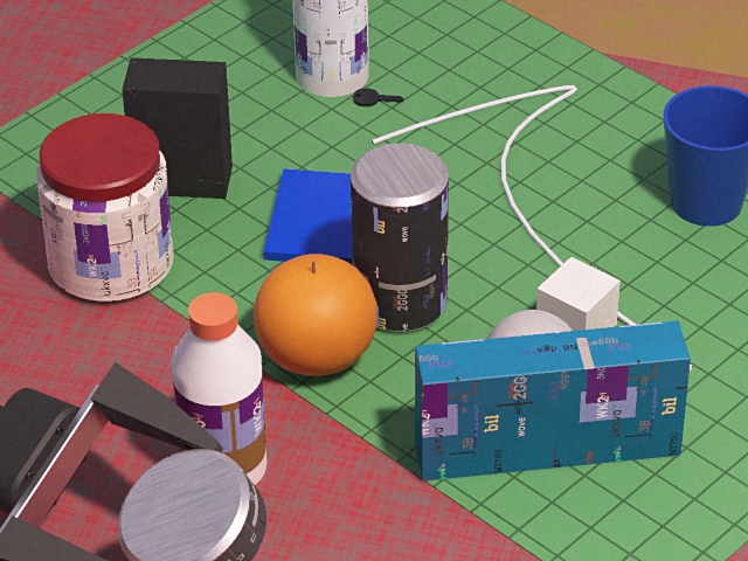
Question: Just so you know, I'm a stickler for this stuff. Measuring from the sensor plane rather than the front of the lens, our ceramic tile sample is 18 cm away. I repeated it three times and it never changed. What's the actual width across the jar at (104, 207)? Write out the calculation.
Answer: Distance from the camera ≈ 175.6 cm
Edges: (41, 214), (168, 200)
Size in pixels = √((168 - 41)² + (214 - 200)²) = 128 px
Focal length ≈ 2530 px
Real size = distance from the camera · size in pixels / focal length = 175.6 · 128 / 2530 = 8.9 cm
